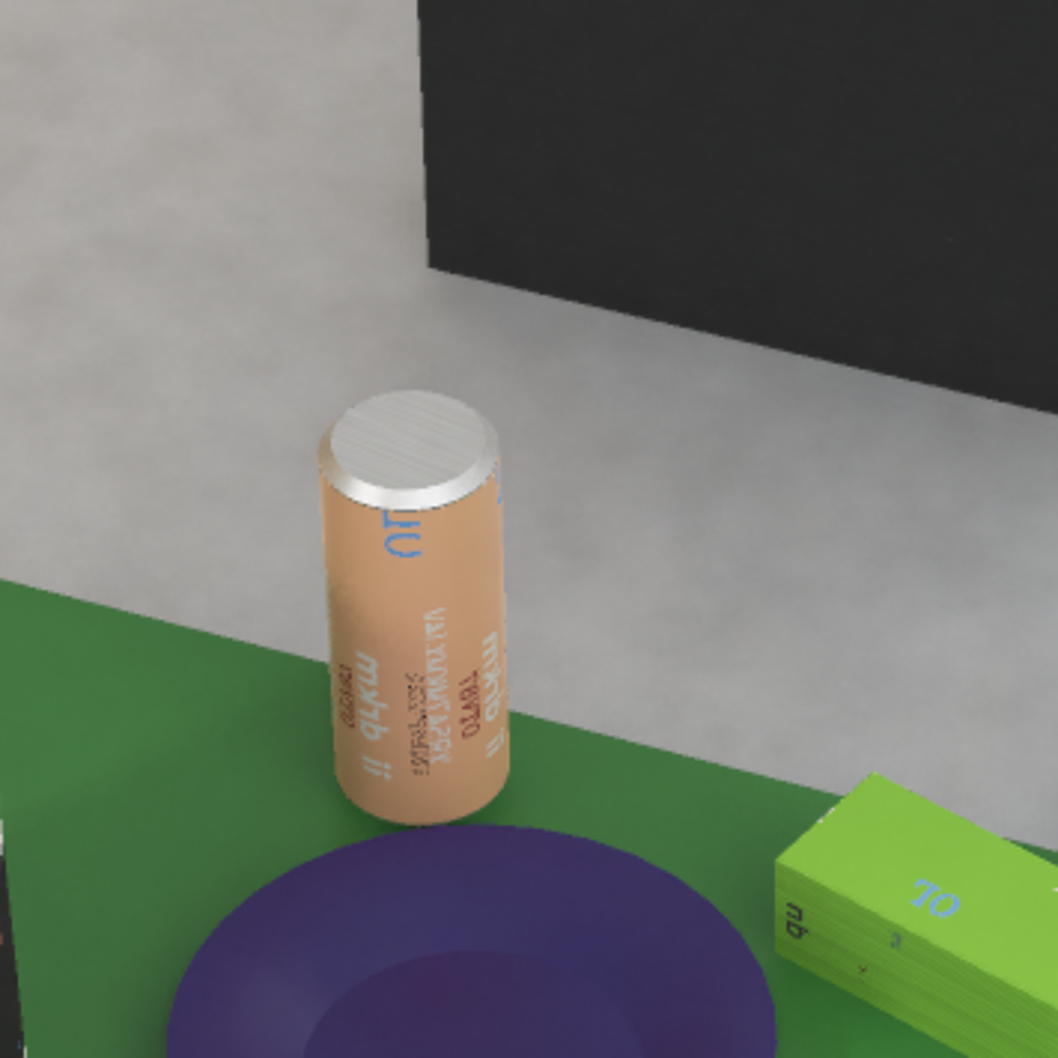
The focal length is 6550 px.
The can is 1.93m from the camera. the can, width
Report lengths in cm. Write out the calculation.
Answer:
Depth = 193.0 cm (as stated)
Endpoints: (330, 611), (503, 604)
Size in the image = sqrt((503 - 330)^2 + (611 - 604)^2) = 173 px
True size = depth * size in the image / focal length = 193.0 * 173 / 6550 = 5.1 cm
